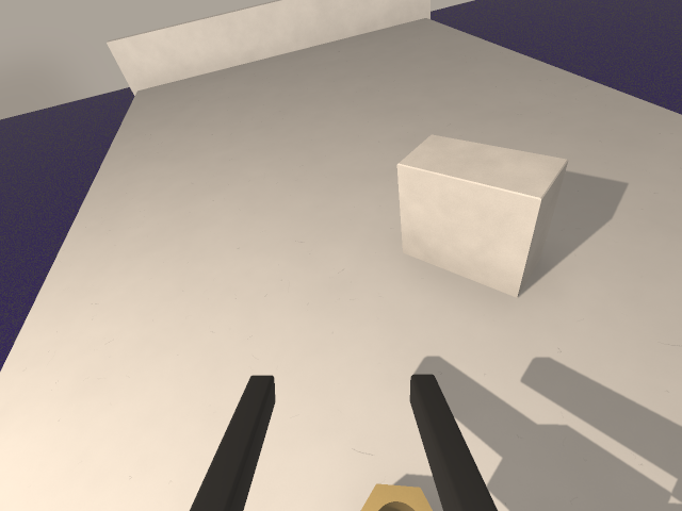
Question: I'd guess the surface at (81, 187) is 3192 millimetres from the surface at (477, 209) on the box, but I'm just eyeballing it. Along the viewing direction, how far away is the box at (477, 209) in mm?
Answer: 256 millimetres.

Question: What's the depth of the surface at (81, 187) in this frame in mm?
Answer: 2316 millimetres.

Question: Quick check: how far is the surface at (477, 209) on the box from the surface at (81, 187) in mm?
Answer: 2709 millimetres.

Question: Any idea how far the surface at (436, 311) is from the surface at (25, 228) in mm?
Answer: 2551 millimetres.

